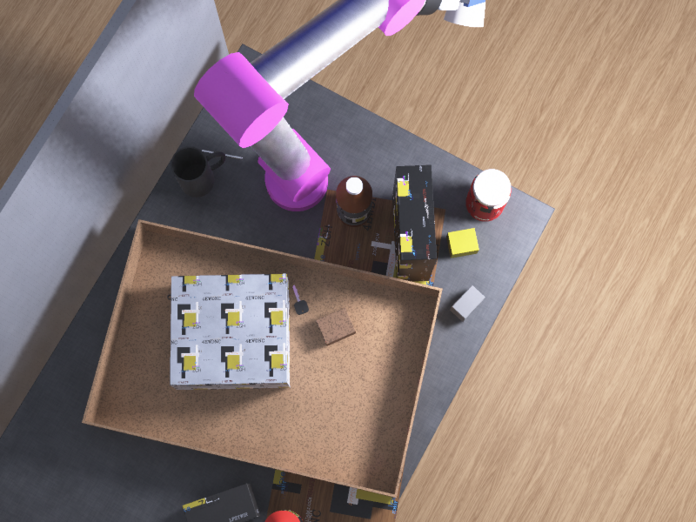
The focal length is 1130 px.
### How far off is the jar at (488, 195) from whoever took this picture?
About 2.14 m

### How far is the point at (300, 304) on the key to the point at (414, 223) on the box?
About 0.32 m

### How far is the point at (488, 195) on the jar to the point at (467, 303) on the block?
About 0.21 m

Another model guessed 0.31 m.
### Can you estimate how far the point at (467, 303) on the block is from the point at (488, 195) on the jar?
About 0.21 m

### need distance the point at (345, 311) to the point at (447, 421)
About 0.83 m

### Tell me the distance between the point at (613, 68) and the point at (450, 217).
About 1.09 m

